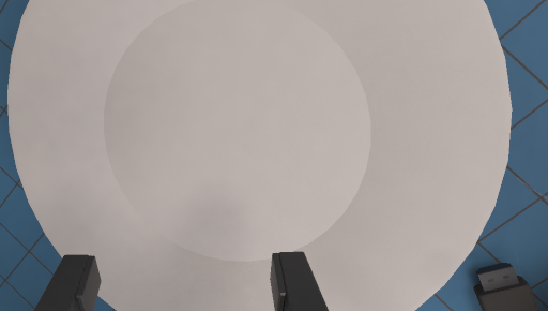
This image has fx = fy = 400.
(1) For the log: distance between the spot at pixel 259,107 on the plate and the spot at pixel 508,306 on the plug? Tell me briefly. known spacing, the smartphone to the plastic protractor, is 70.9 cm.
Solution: Close to 14 cm.
